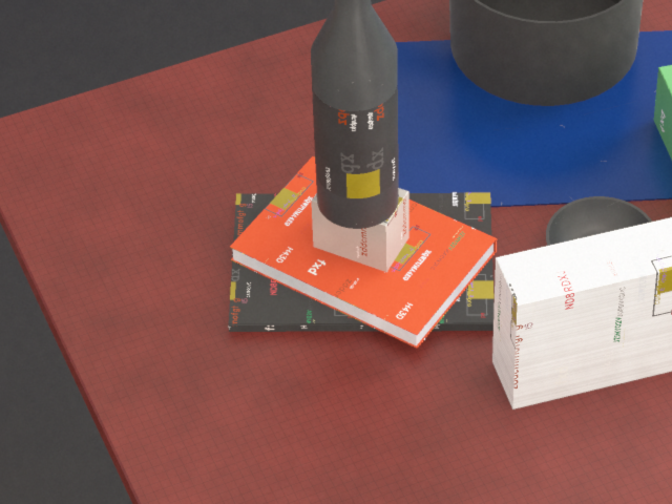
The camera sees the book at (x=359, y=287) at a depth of 2.4 m.
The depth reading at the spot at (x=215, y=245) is 2.5 m.
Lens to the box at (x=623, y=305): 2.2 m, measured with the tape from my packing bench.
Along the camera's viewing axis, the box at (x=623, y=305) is 2.2 m out.
